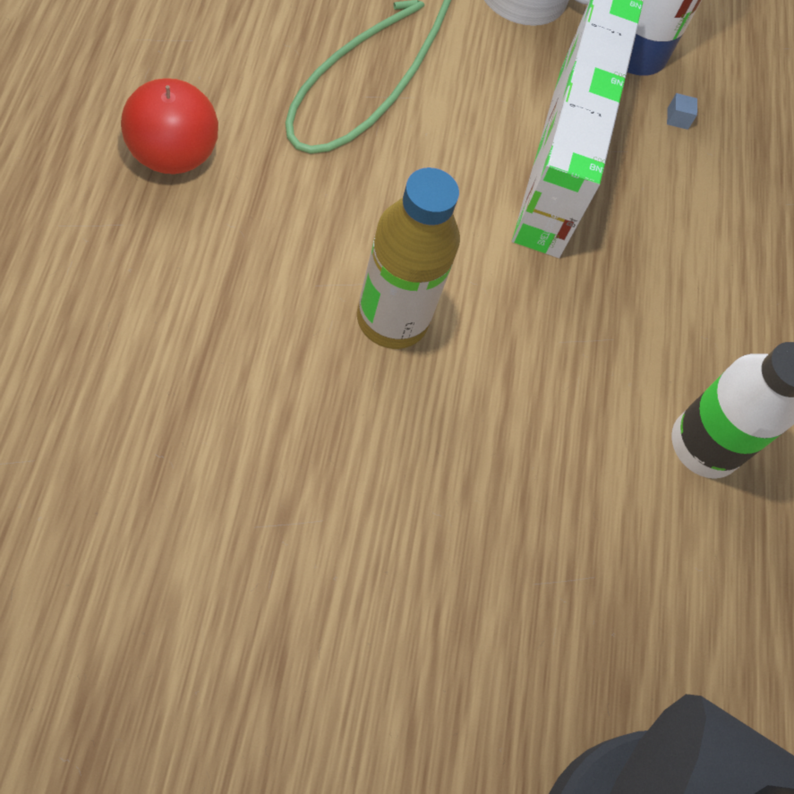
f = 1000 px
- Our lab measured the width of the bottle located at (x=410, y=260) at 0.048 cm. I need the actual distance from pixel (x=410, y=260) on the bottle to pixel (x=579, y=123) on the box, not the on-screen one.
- 0.176 meters.
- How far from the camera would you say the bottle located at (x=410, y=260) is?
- 0.581 meters.
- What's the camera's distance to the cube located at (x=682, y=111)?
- 0.802 meters.
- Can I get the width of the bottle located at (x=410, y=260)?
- About 0.048 meters, going by the photo. Is 0.048 cm a typo?
